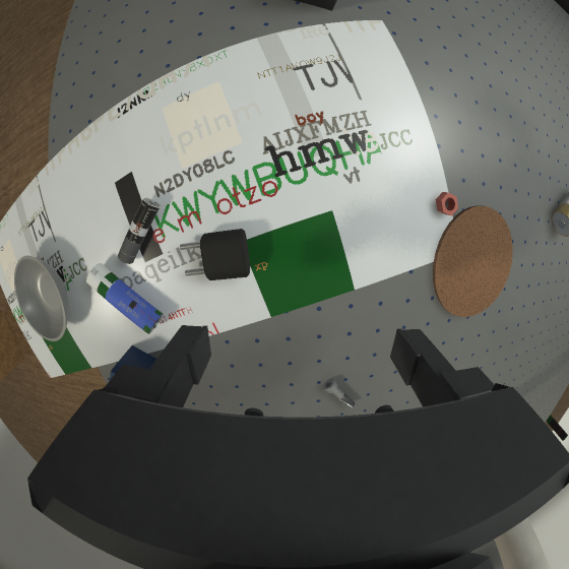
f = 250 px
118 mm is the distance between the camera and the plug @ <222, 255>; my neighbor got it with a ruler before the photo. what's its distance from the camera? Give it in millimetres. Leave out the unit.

118

